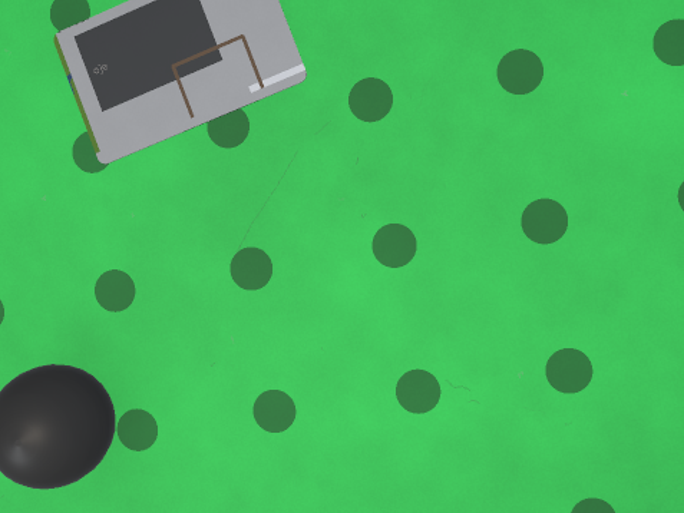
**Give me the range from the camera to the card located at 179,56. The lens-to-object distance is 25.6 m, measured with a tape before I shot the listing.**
I think there's been a mix-up: it looks like 25.6cm, not 25.6 m.

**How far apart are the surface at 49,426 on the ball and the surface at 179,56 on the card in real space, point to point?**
about 13.9cm

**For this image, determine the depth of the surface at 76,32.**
about 26cm

